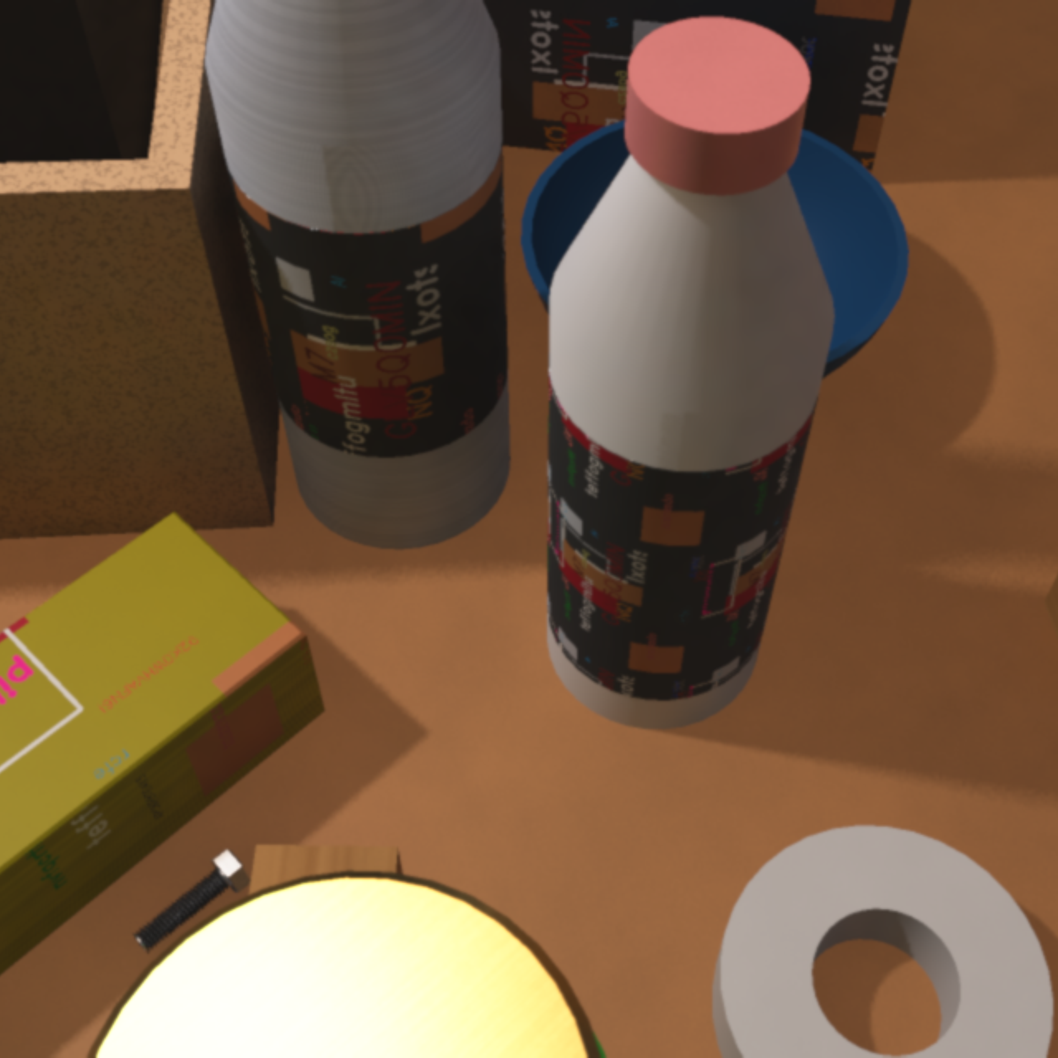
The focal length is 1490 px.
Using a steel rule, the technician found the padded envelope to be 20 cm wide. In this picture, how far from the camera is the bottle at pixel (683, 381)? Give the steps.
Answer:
Real size ≈ 5.2 cm
Endpoints: (549, 371), (821, 374)
Apparent size = √((821 − 549)² + (374 − 371)²) = 272 px
Depth = focal length × real size ÷ apparent size = 1490 × 5.2 ÷ 272 = 28.5 cm
